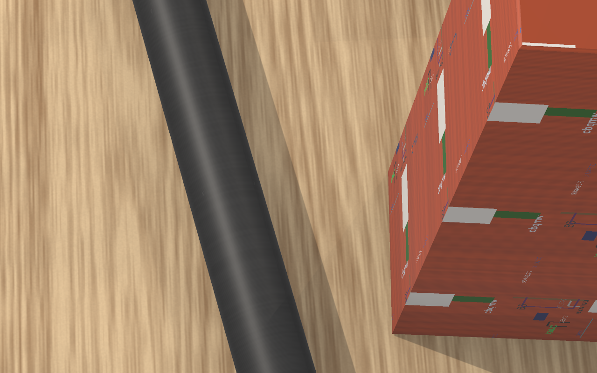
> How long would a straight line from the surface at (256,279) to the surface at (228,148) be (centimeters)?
About 4.7cm, straight-line.
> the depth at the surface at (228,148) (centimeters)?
It's about 68.7cm away.
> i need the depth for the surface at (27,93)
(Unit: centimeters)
That's 71.5cm.
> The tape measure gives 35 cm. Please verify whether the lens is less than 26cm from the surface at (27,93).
No.
